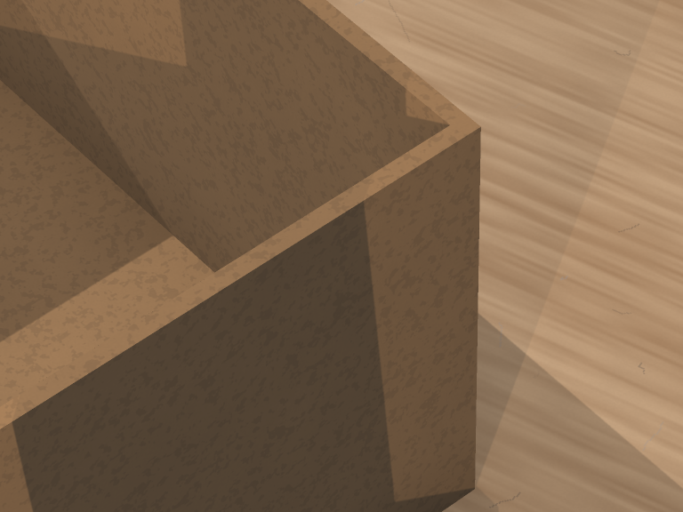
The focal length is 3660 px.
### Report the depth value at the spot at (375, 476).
1146 millimeters.

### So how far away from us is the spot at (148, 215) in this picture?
1274 millimeters.

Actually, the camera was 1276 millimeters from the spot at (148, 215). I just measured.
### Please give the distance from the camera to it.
1276 millimeters.

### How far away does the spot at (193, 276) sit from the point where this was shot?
1256 millimeters.

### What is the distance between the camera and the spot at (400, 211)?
1067 millimeters.

